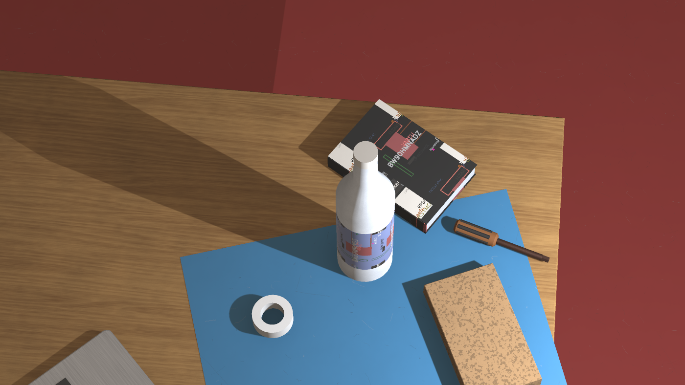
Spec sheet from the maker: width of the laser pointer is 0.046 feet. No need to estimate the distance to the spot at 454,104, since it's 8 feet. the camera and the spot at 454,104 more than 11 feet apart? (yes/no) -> no
